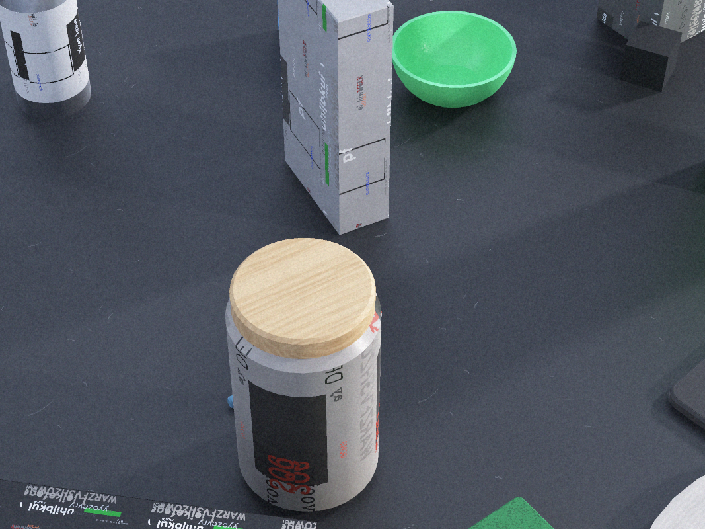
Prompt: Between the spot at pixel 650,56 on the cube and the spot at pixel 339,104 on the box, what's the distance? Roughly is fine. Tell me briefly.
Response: About 29 centimetres, straight-line.

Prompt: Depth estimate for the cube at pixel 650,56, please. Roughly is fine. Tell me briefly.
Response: The cube at pixel 650,56 sits about 106 centimetres away.

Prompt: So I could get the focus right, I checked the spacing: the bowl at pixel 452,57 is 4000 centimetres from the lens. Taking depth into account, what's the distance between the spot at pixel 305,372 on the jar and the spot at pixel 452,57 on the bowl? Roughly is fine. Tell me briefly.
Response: Close to 44 centimetres.

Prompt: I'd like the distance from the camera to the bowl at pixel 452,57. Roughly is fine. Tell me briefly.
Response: It looks closer to 109 centimetres, so I'd double-check that 4000 centimetres.

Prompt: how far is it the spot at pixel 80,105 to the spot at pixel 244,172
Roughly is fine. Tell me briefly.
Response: Looks like 14 centimetres.

